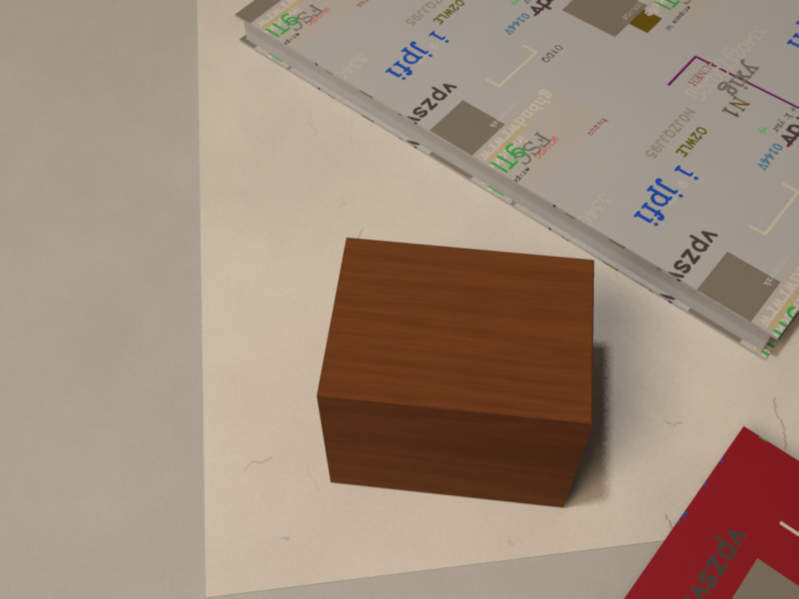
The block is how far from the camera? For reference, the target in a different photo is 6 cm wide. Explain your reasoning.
Actual span ≈ 5.7 cm
Edge pixels: (323, 360), (592, 385)
Apparent span = √((592 - 323)² + (385 - 360)²) = 270 px
Focal length ≈ 990 px
Depth = focal length · actual span / apparent span = 990 · 5.7 / 270 = 20.9 cm
